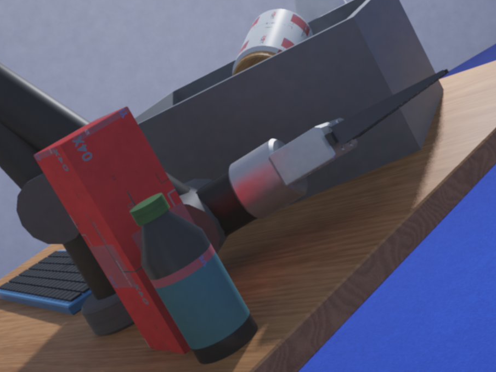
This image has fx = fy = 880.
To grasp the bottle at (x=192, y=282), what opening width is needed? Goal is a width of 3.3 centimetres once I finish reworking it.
I'd estimate 5.6 centimetres.
